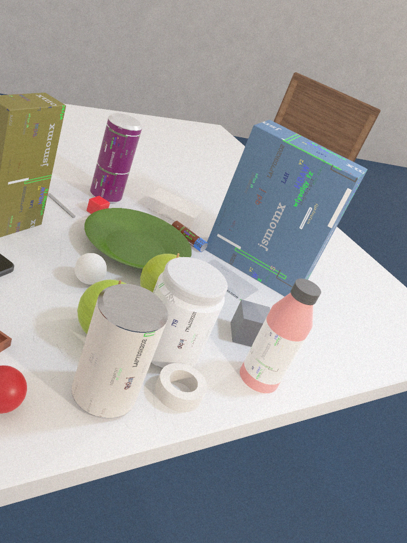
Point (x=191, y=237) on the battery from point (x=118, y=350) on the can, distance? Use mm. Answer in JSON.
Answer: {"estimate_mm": 401}
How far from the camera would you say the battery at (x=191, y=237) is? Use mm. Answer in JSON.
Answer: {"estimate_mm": 865}
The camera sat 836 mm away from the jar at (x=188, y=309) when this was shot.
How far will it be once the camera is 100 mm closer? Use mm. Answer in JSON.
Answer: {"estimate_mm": 736}
